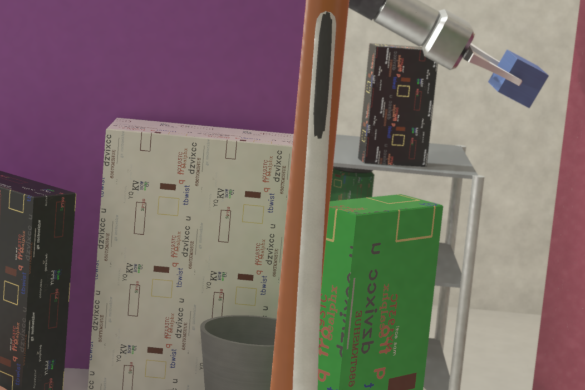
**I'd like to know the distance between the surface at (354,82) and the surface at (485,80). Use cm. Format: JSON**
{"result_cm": 38}

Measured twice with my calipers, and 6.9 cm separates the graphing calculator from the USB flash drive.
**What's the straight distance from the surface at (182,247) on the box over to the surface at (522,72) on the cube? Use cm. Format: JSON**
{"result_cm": 69}

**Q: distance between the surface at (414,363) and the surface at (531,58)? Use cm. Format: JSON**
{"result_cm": 361}

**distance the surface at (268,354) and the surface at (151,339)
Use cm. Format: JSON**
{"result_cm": 13}

